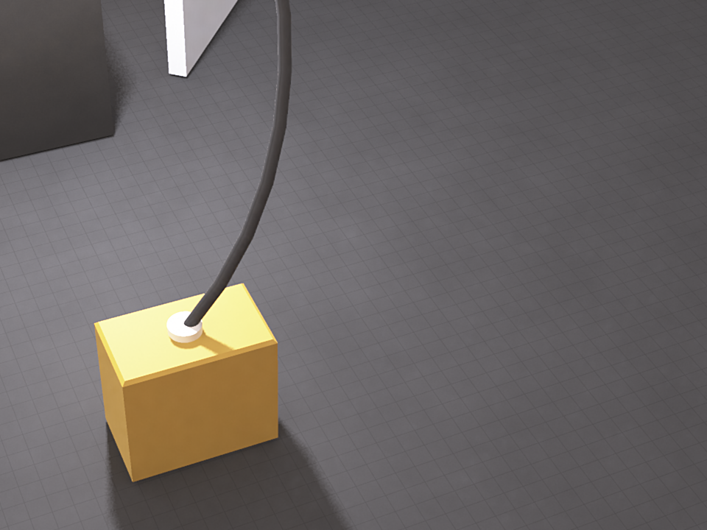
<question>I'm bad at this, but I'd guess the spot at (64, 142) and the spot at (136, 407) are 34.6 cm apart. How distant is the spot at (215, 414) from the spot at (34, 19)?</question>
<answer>32.5 cm</answer>
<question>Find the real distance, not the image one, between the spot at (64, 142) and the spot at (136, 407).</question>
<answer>32.4 cm</answer>
